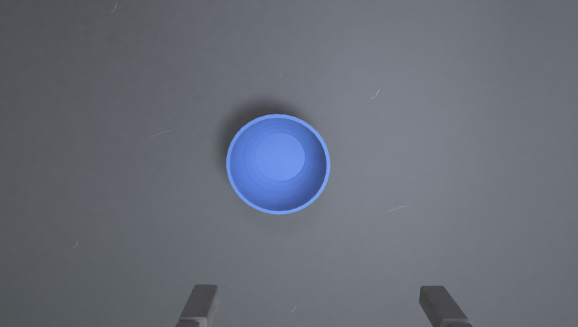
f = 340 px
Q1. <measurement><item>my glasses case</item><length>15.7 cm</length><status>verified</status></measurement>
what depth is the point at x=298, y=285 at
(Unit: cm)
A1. 36.4 cm

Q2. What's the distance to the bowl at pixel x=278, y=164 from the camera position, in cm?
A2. 32.5 cm

